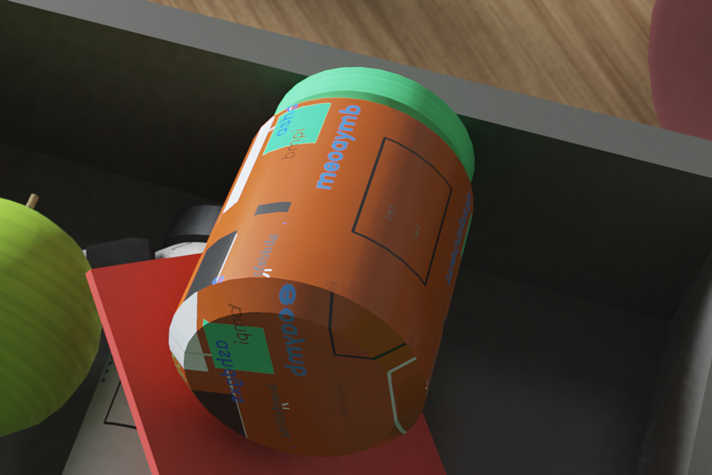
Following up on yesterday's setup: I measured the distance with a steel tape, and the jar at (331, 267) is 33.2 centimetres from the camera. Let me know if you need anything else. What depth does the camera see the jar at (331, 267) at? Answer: 33.2 centimetres, going by the figure you gave.
